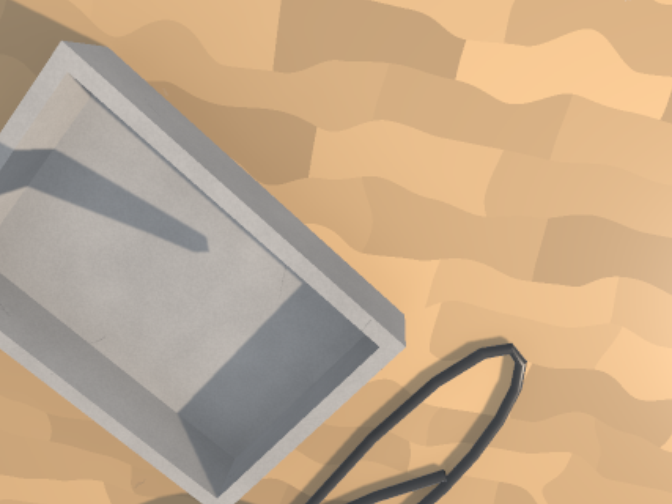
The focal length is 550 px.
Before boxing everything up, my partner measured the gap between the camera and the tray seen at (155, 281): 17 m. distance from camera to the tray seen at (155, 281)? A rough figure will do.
17 m can't be right. It looks like about 17 cm.

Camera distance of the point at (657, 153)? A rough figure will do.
Roughly 15 cm.

